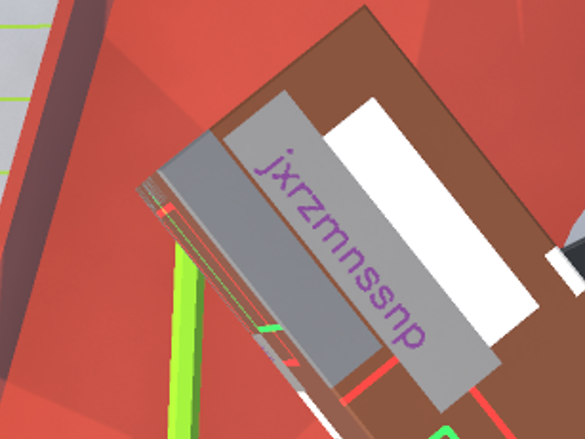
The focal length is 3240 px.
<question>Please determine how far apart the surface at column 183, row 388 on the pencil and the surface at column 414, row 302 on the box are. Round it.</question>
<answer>My estimate is 0.13 m.</answer>
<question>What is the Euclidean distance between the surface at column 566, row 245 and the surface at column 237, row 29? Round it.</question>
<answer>Around 0.11 m.</answer>
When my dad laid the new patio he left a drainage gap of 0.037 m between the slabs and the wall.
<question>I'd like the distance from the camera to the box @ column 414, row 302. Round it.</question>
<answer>It's about 0.76 m away.</answer>
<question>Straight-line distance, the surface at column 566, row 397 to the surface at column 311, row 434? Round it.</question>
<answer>Looks like 0.13 m.</answer>
